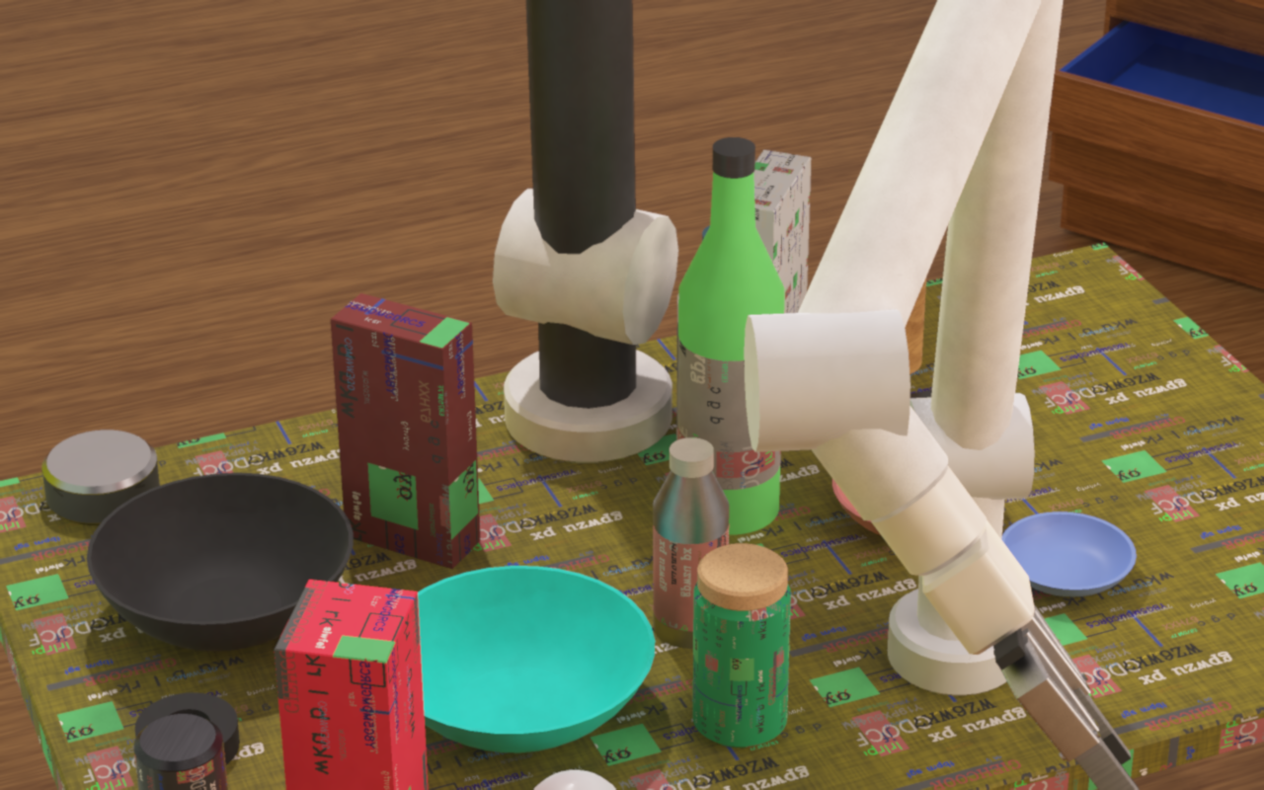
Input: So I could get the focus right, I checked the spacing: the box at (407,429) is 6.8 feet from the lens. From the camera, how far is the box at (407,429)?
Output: 6.8 feet
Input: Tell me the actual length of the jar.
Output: 0.4 feet
